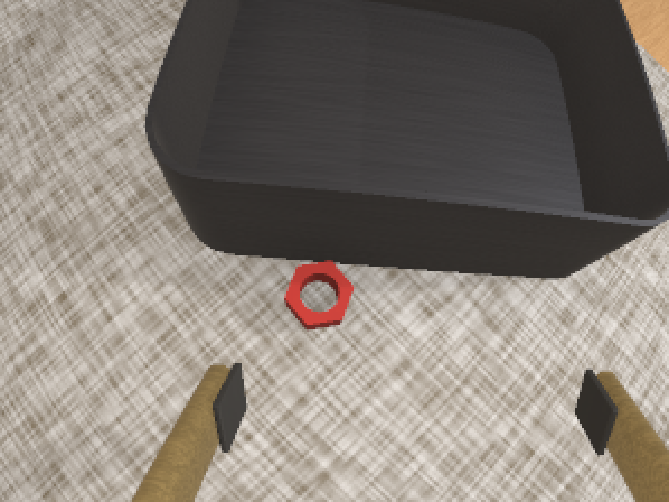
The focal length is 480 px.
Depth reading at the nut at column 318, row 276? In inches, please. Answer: 8.1
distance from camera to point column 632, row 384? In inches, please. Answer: 8.2
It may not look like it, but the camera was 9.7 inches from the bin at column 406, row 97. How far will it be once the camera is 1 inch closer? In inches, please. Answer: 8.7
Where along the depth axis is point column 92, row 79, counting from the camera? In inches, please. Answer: 9.4
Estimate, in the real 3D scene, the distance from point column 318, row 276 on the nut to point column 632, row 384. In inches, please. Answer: 6.7
